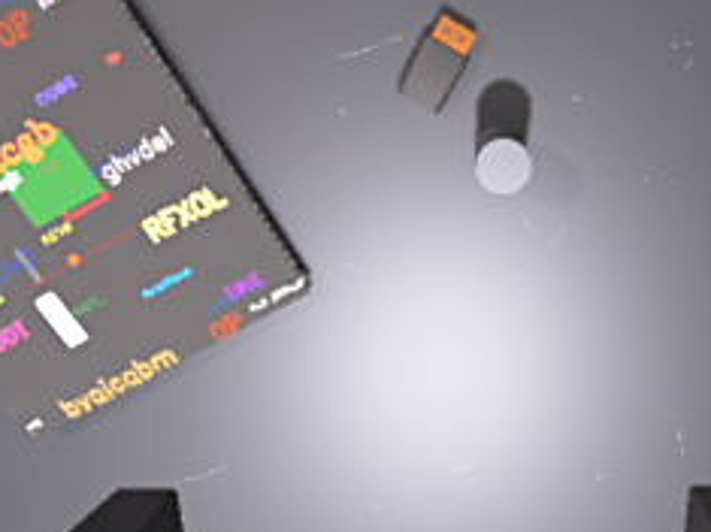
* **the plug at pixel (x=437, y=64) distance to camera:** 33.8 cm
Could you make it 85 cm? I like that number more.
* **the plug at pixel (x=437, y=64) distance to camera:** 33.8 cm
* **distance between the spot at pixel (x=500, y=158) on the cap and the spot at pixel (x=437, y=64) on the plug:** 4.3 cm
